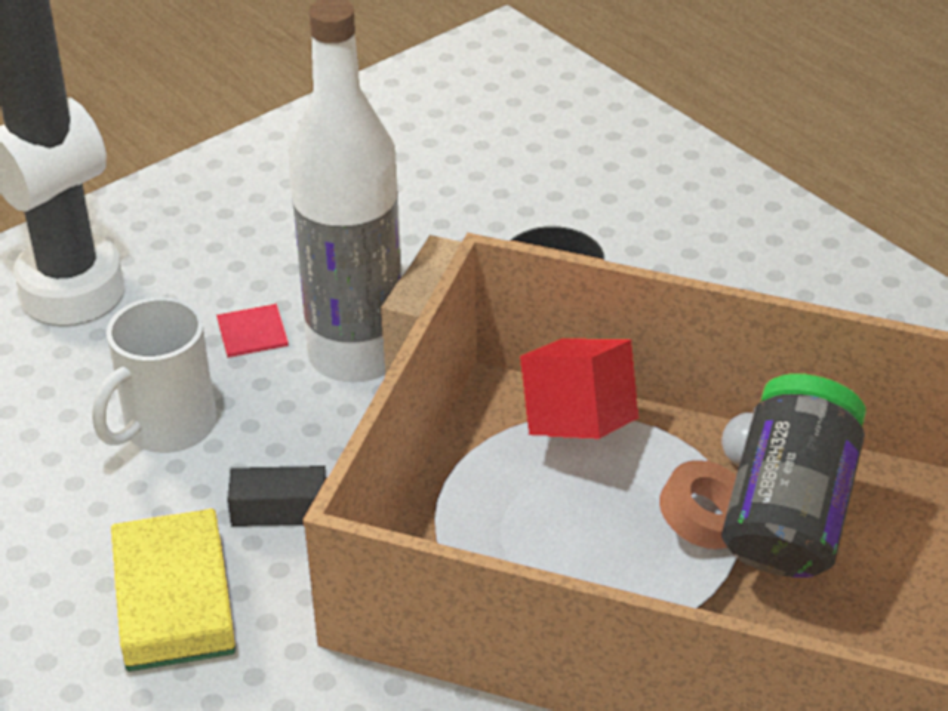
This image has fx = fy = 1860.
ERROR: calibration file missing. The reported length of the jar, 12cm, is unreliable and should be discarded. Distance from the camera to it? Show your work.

True size ≈ 13.0 cm
Edges: (772, 572), (820, 378)
Size in pixels = √((820 − 772)² + (572 − 378)²) = 200 px
Distance from the camera = focal length × true size ÷ size in pixels = 1860 × 13.0 ÷ 200 = 120.9 cm
